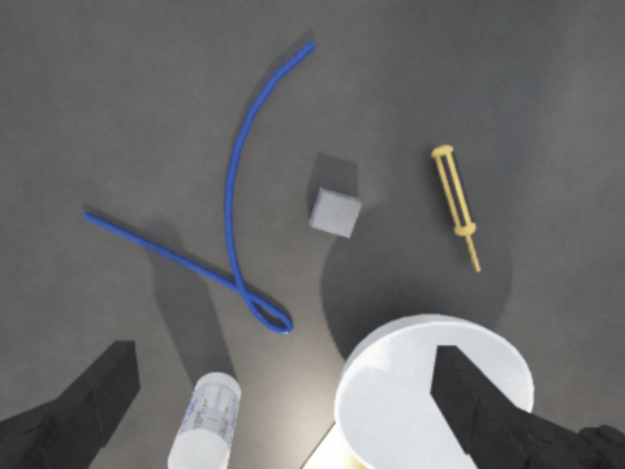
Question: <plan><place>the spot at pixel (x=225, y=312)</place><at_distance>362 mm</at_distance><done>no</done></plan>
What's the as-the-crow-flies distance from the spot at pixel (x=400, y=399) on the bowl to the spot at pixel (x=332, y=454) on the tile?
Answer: around 101 mm

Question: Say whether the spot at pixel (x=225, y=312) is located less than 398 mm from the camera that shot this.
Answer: yes

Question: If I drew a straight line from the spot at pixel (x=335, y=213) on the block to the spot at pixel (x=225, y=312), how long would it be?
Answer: around 143 mm

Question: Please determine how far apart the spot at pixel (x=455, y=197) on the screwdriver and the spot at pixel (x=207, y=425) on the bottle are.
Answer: around 277 mm

